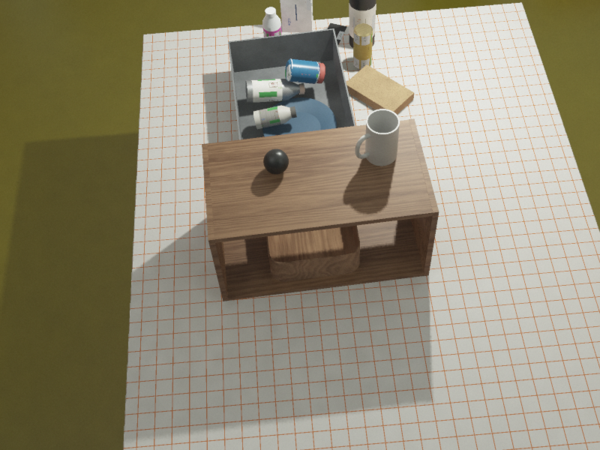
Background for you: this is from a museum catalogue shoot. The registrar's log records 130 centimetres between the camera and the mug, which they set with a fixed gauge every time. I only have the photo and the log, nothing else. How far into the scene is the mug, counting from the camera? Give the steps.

Depth ≈ 130.0 cm (your figure)
Answer: 130.0 cm
